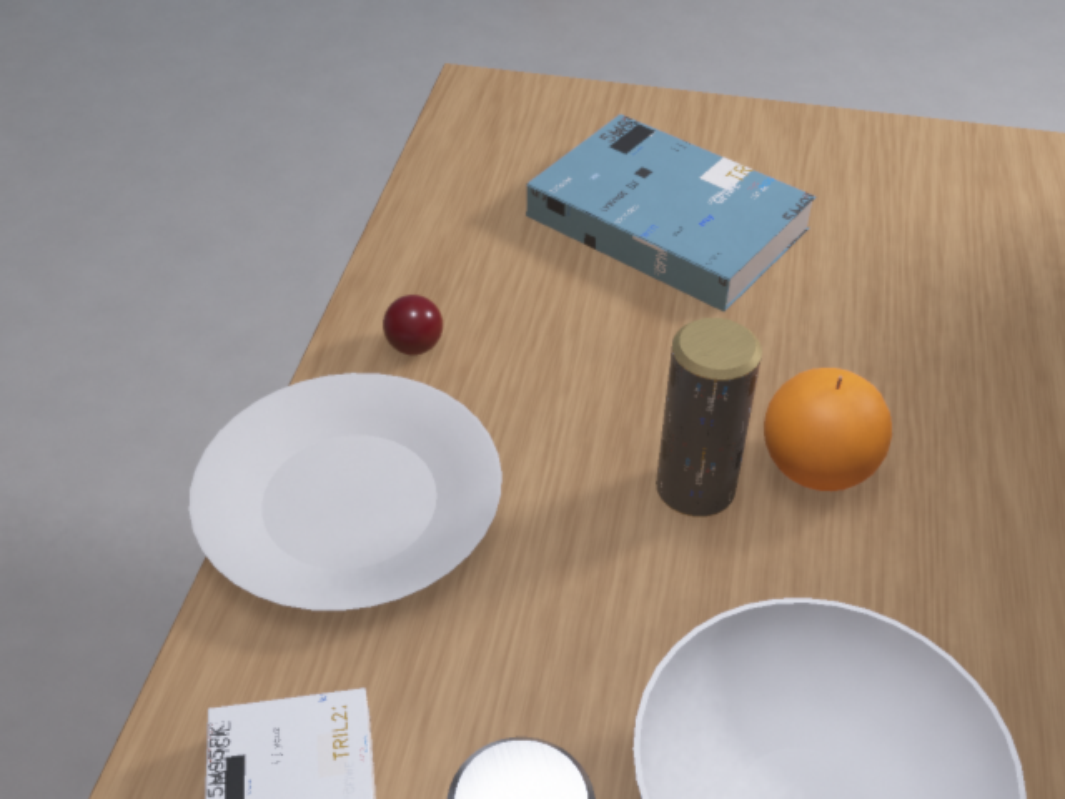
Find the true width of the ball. 42mm
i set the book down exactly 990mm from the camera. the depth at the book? 990mm
